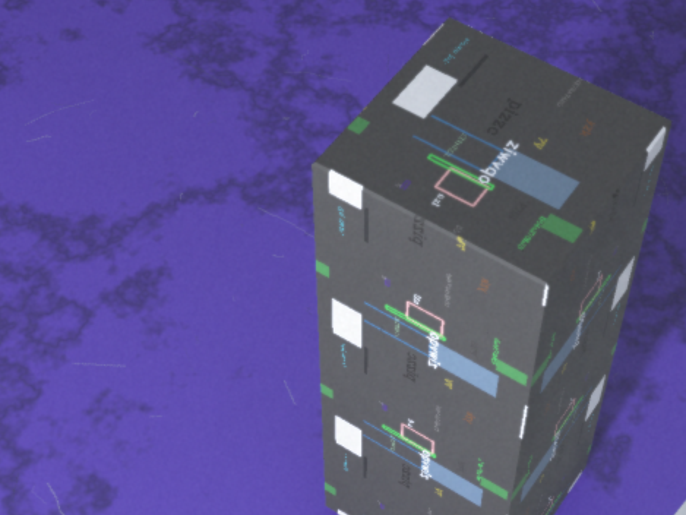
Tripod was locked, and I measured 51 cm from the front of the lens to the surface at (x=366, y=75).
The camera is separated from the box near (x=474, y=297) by 29.1 cm.
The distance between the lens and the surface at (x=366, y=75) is 51 cm.
